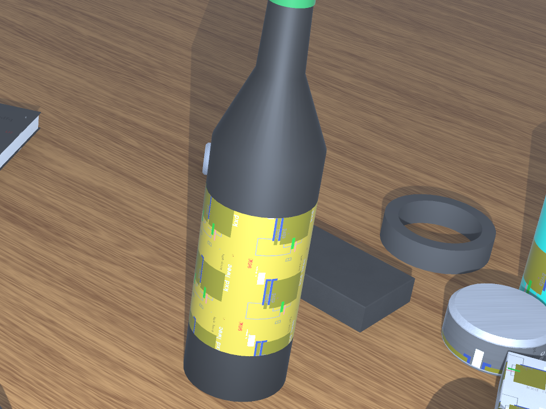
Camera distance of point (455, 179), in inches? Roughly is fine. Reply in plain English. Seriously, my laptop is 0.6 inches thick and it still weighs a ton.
That's 47 inches.
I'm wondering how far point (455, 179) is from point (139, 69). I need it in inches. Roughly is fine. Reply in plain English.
About 15 inches apart.
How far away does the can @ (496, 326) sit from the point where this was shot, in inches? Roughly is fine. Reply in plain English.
About 35 inches.
